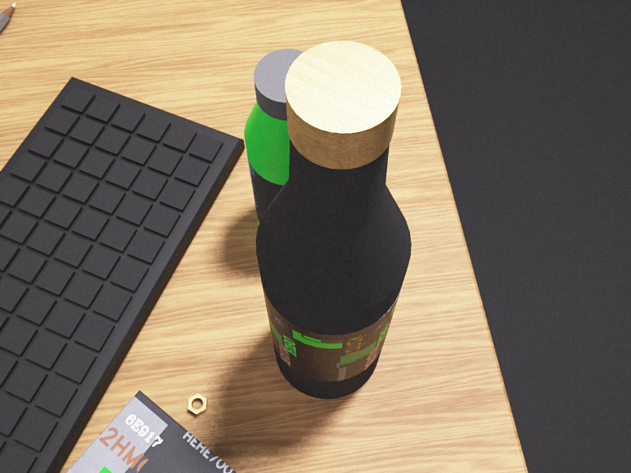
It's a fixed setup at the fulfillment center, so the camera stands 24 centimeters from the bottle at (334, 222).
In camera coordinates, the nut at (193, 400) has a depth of 42 centimeters.
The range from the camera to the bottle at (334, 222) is 24 centimeters.
